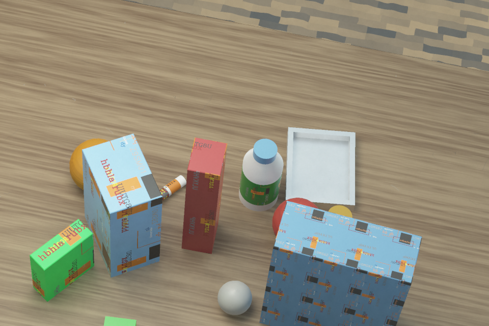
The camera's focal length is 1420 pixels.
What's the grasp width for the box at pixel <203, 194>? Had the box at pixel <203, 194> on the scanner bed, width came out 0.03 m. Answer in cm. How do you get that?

True size ≈ 3.0 cm (given)
No estimate is needed, so the answer is 3.0 cm.
